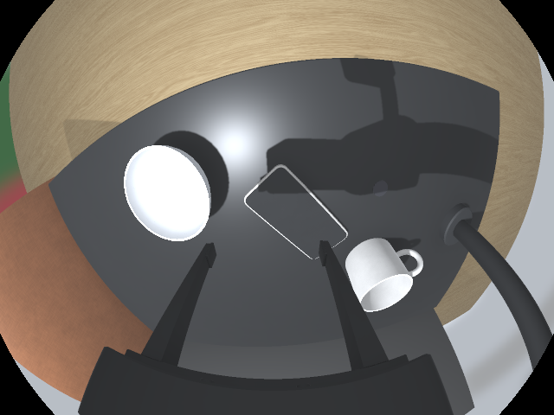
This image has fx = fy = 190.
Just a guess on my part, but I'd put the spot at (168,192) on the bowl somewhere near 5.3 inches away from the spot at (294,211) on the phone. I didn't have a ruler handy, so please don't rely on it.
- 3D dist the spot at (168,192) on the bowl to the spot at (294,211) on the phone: 7.1 inches
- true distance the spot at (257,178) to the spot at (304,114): 3.8 inches
